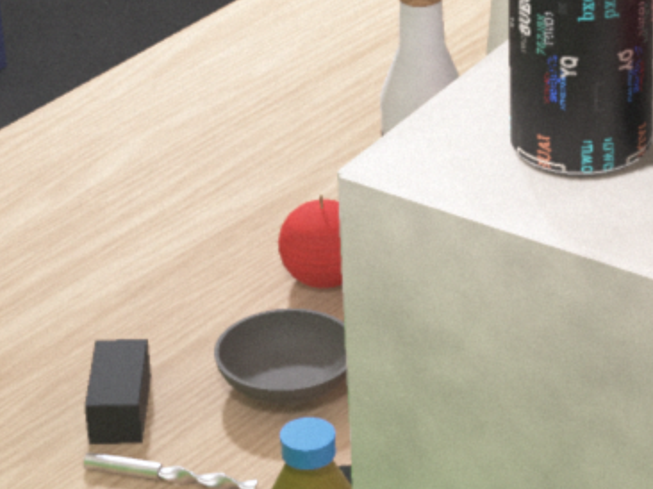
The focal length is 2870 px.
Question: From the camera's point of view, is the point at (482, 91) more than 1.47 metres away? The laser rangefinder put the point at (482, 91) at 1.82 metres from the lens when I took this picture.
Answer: yes

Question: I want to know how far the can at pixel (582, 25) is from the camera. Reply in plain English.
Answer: 1.67 metres from the camera.

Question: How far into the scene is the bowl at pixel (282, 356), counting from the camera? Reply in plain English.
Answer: 2.57 metres from the camera.

